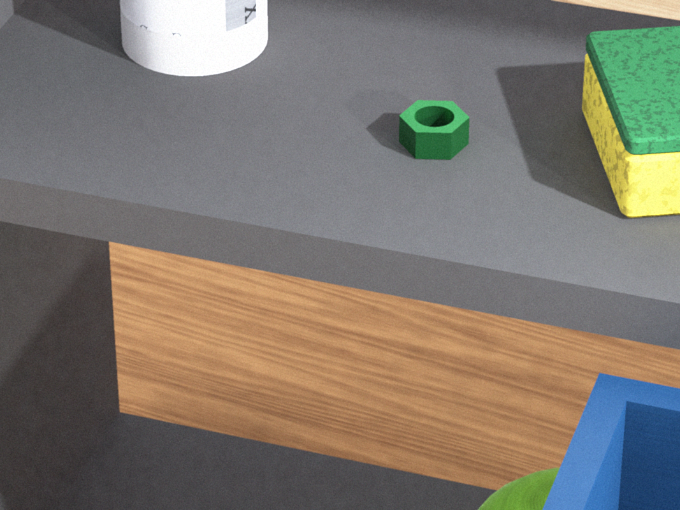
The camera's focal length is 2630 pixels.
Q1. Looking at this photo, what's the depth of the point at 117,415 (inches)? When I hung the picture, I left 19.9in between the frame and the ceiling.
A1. 42.6

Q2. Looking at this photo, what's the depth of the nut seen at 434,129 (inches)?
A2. 32.4

